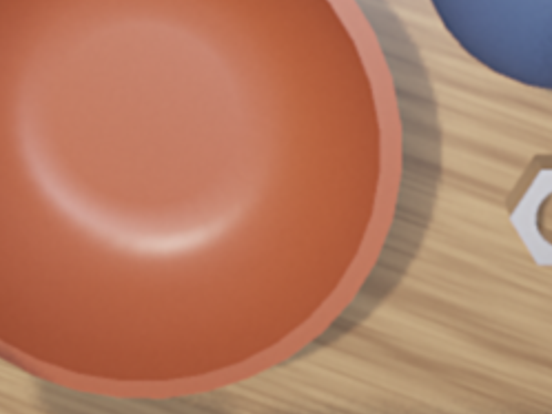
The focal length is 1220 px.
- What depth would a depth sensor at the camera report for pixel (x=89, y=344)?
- 199 mm
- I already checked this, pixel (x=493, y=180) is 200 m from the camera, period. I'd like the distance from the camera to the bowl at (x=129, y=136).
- 201 mm
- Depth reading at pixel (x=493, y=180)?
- About 204 mm, going by the photo. Is 200 m a typo?
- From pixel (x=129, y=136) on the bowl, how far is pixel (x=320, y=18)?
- 41 mm
